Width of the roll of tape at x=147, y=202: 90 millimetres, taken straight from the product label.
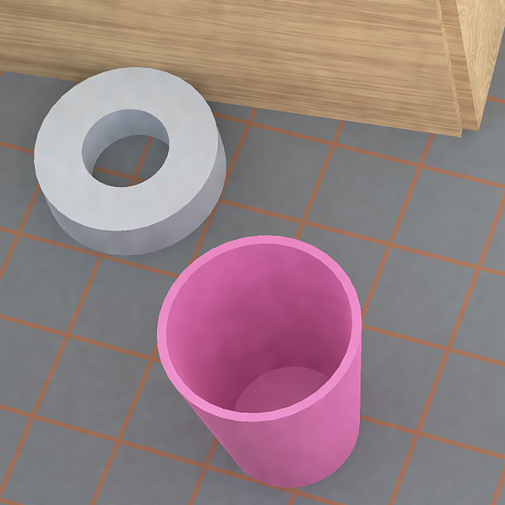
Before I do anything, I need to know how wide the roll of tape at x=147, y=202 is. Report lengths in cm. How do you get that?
Real size = 9.0 cm (from the question)
Answer: 9.0 cm
